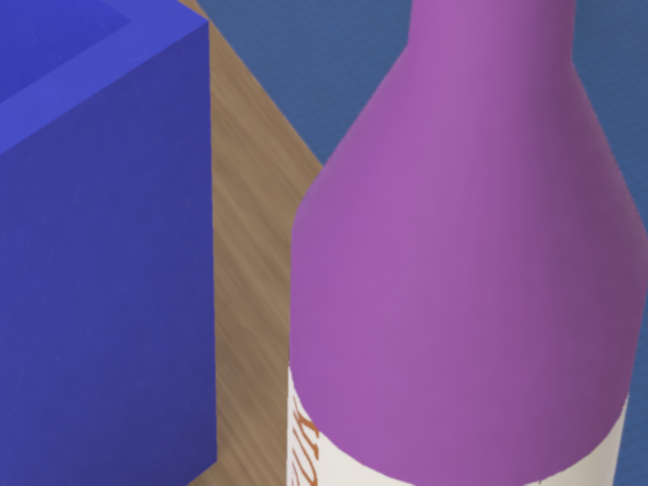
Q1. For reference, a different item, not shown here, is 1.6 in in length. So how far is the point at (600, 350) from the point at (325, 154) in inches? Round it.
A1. 55 in.

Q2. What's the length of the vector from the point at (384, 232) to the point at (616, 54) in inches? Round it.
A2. 60 in.

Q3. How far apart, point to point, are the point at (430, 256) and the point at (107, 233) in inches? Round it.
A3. 6 in.

